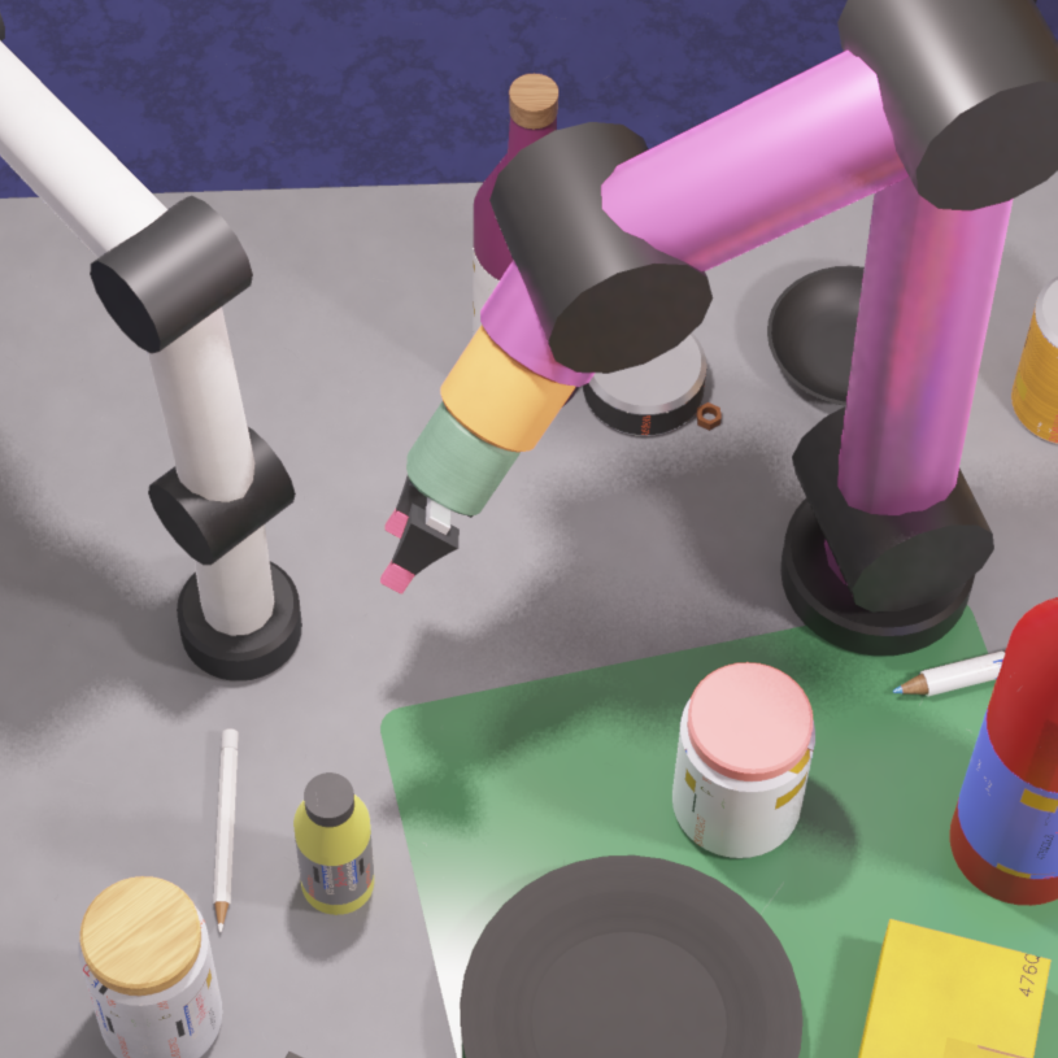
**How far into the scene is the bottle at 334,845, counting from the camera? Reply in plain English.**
1.67 meters from the camera.

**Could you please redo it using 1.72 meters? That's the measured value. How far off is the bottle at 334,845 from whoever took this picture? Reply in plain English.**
The stated value is 1.72 meters.

